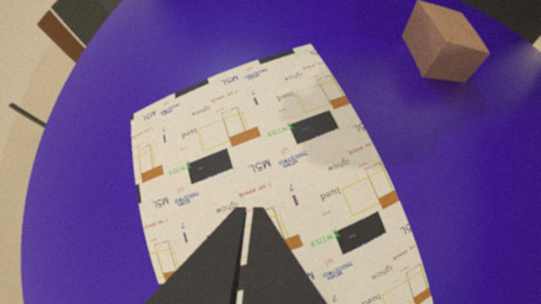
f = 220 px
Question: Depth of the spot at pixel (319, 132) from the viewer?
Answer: Approx. 173 millimeters

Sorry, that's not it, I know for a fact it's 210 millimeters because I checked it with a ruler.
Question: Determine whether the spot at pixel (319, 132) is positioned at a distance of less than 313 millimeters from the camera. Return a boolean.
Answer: True

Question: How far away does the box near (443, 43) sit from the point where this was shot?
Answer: Approx. 163 millimeters

